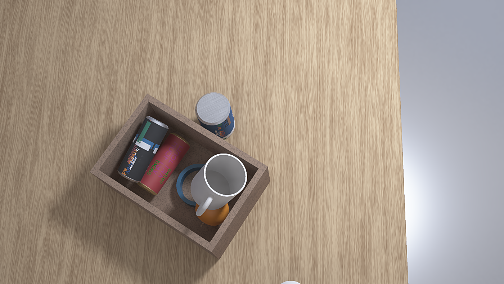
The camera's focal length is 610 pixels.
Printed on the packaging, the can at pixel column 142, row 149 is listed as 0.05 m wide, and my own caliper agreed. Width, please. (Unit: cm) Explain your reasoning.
Physical span = 5.0 cm, as given
So the width is 5.0 cm.
